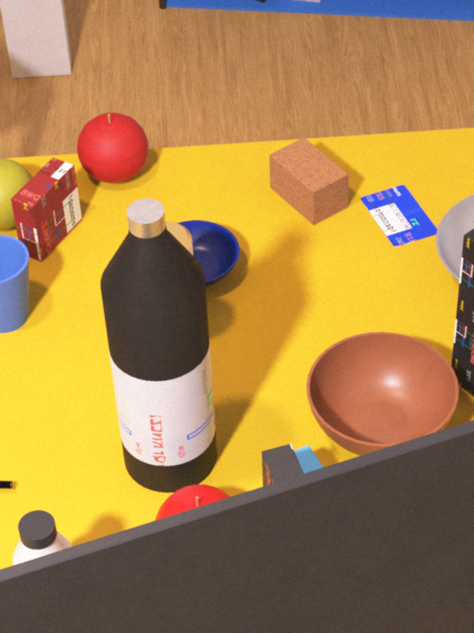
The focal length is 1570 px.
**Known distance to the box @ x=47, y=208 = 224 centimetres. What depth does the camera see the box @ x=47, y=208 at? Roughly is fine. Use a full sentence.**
The box @ x=47, y=208 is at a depth of 224 centimetres.

